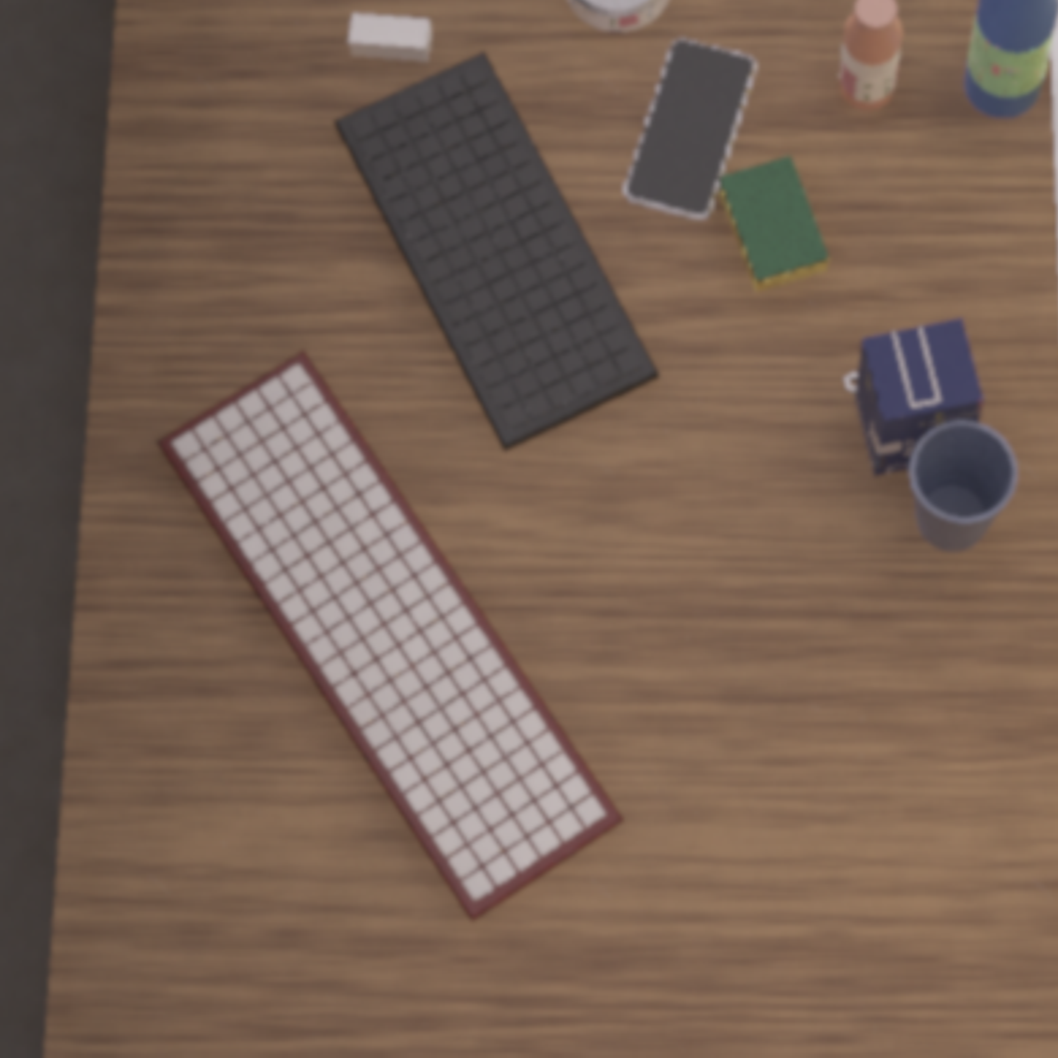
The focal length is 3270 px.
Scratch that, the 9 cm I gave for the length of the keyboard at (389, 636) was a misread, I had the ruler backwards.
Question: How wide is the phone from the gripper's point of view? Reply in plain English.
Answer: Probably around 7 cm.

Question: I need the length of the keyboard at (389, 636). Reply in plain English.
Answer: Roughly 43 cm.

